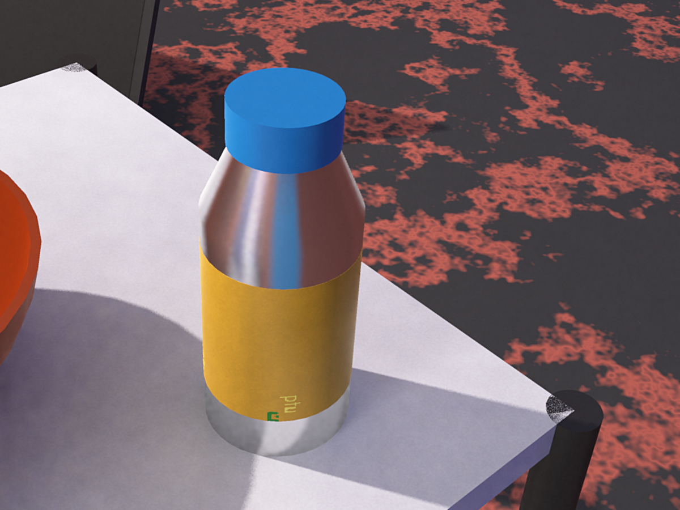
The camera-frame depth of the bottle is 264 millimeters.
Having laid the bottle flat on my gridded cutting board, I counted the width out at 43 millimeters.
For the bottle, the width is 43 millimeters.
